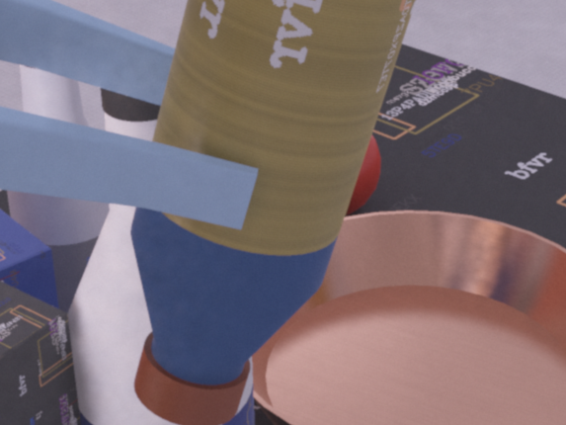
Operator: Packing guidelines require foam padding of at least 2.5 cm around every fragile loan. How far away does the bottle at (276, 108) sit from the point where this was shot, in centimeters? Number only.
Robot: 30.7
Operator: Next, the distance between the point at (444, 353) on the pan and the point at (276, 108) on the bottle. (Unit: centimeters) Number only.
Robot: 54.1
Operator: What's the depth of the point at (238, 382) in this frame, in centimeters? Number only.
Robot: 36.4
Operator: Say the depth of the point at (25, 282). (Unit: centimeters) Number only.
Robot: 61.7
